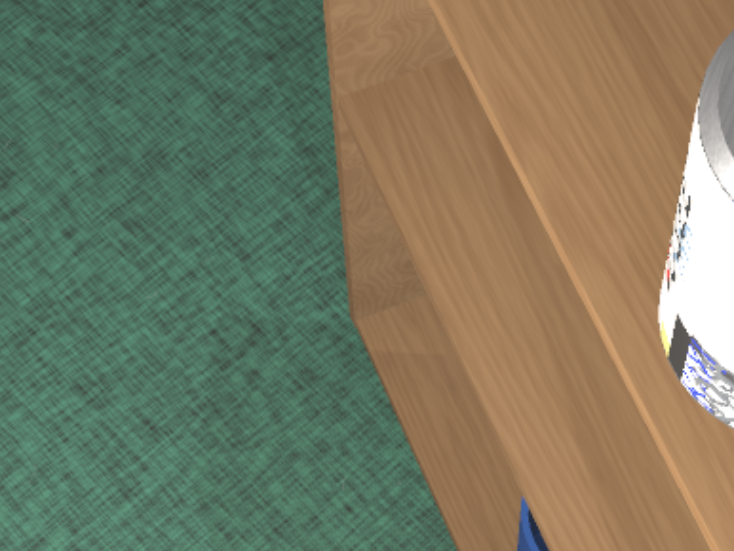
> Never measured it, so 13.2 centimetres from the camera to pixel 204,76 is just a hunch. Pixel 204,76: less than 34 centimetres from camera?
no
